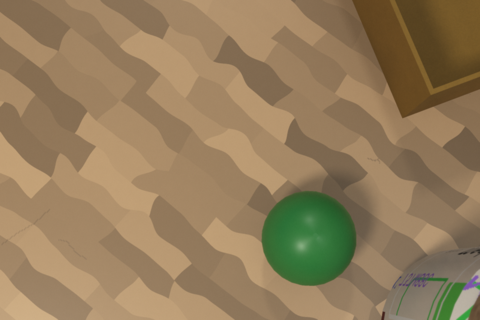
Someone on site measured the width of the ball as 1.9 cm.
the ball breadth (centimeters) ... 1.9
